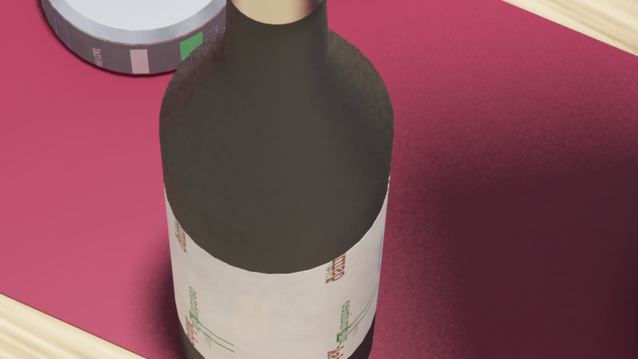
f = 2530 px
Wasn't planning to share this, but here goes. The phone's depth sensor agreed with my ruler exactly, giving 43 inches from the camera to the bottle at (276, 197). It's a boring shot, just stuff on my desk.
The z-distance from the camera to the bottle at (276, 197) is 43 inches.
